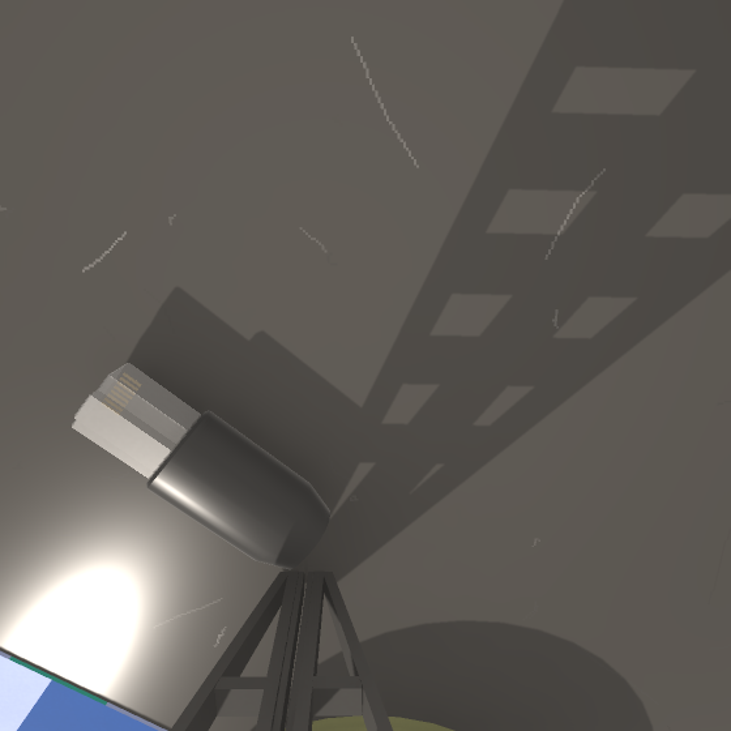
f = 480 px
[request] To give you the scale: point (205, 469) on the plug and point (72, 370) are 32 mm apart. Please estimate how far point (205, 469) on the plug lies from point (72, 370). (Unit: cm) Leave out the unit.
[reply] 3.2
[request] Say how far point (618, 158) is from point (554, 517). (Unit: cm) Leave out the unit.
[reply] 6.5
